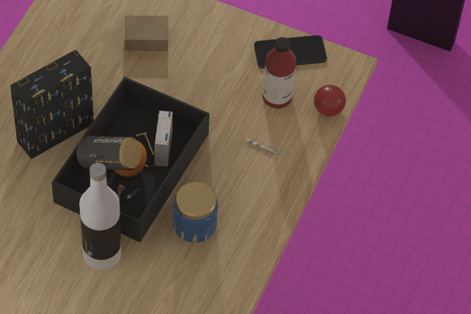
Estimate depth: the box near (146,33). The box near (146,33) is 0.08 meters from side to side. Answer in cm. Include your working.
True size ≈ 8.0 cm (your figure)
Endpoints: (125, 33), (167, 33)
Size in pixels = 167 - 125 = 42 px
Focal length ≈ 1620 px
Distance = focal length * true size / size in pixels = 1620 * 8.0 / 42 = 308.6 cm
